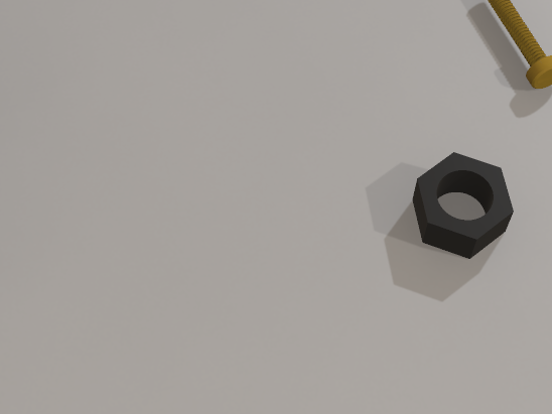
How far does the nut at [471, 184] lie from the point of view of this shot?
203 mm
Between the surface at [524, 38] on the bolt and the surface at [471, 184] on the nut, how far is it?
36 mm
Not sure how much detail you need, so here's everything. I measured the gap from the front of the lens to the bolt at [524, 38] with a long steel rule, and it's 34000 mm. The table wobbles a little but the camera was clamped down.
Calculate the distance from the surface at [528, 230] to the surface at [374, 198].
30 mm
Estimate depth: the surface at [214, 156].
210 mm
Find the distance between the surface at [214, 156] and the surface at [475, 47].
60 mm
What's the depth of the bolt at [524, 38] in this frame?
I think there's been a mix-up: it looks like 217 mm, not 34000 mm.
